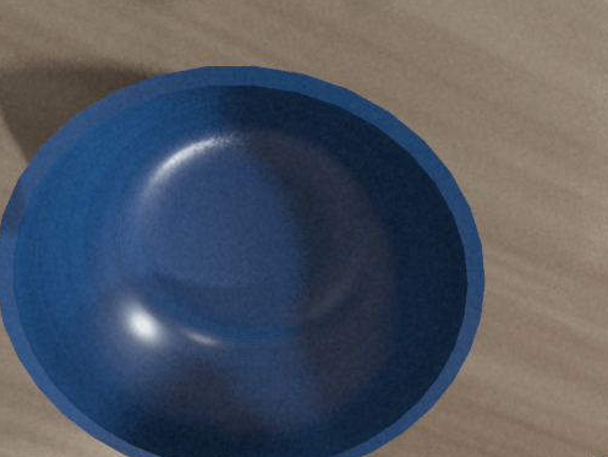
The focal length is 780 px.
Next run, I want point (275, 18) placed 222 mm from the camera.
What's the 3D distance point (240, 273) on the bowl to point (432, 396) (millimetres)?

45 mm

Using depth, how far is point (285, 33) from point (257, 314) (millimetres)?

59 mm

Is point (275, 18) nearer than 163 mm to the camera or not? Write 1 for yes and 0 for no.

1

